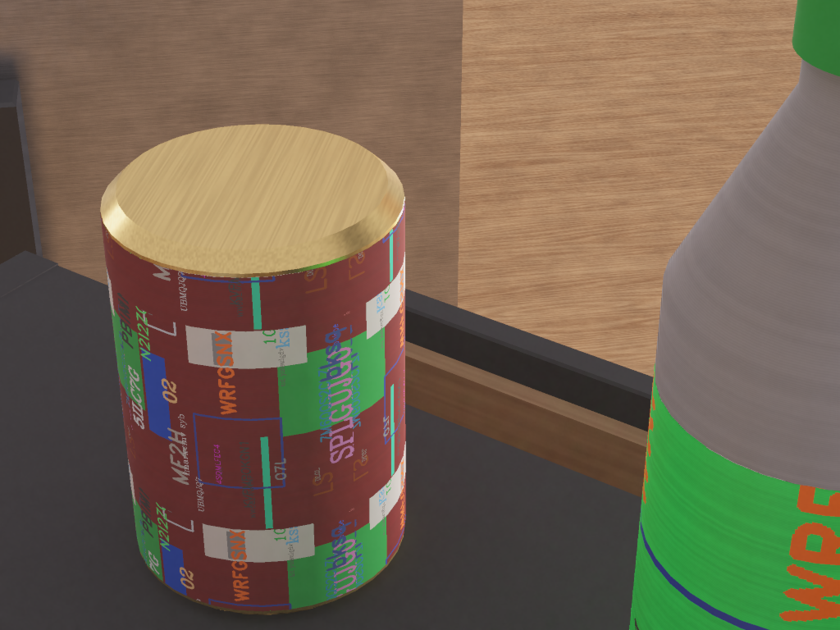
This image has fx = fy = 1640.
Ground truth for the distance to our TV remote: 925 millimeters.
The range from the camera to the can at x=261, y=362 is 384 millimeters.
